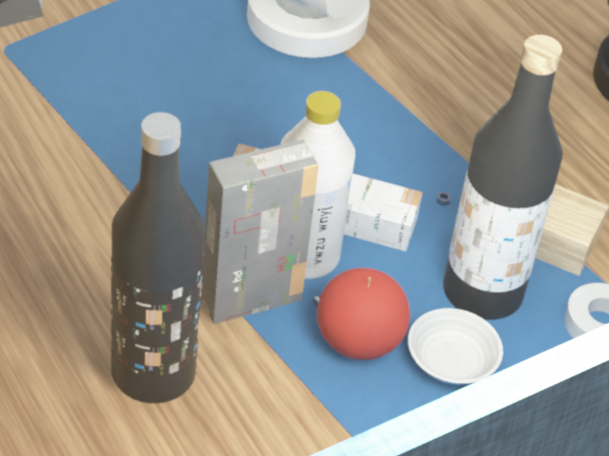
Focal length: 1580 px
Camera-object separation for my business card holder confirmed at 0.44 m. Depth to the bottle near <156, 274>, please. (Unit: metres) about 1.27 m
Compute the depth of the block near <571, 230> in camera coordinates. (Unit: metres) about 1.49 m
